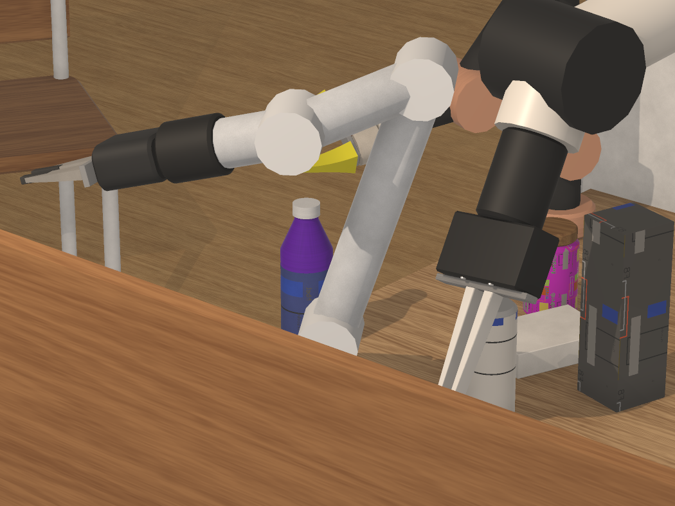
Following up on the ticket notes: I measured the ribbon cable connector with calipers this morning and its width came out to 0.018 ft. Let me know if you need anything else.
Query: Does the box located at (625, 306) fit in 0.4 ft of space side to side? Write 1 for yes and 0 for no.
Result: 1
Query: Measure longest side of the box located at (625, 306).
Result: Roughly 0.7 ft.
